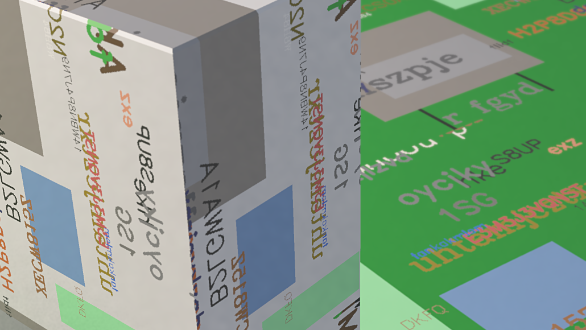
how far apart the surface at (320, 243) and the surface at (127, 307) 2.1 inches
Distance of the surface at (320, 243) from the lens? 11.7 inches
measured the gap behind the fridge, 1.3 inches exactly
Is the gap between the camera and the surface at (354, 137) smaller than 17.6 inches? yep
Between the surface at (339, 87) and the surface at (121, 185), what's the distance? 2.4 inches
